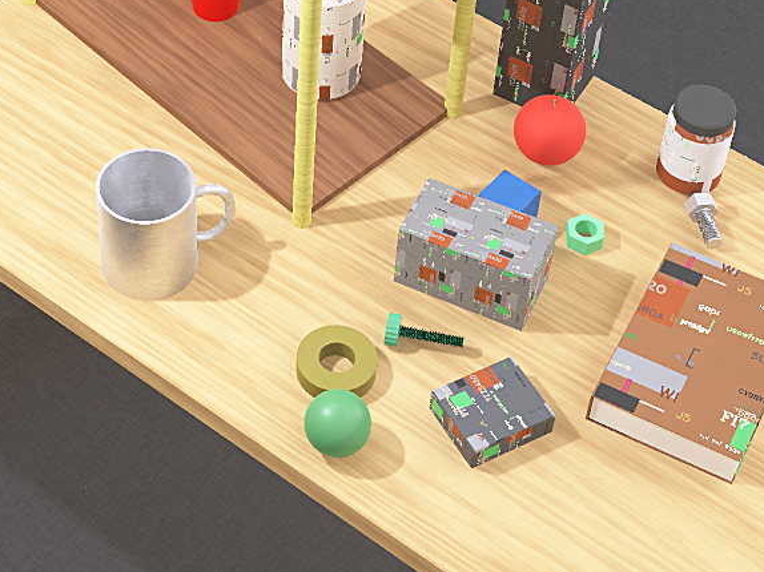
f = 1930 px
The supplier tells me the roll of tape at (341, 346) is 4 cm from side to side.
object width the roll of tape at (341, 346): 4 cm
